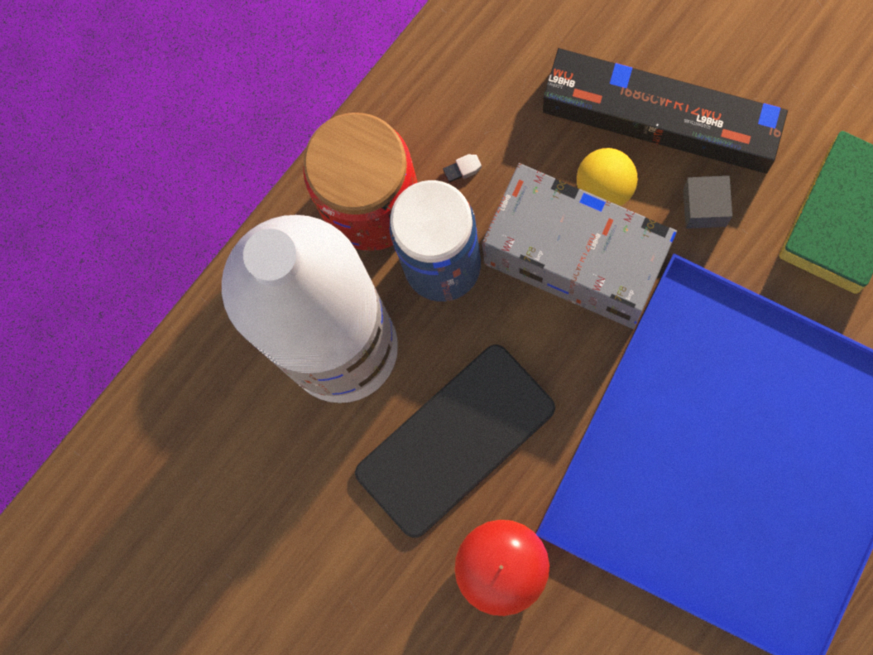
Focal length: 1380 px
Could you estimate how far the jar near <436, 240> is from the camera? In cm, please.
95

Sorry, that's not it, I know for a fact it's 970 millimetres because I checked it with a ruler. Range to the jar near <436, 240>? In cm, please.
97

